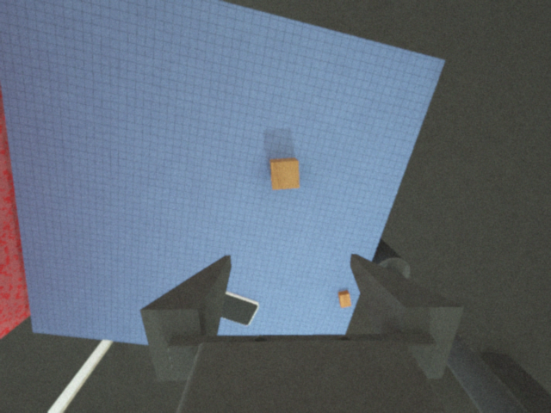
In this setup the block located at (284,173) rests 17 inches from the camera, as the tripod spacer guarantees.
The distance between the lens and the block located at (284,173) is 17 inches.
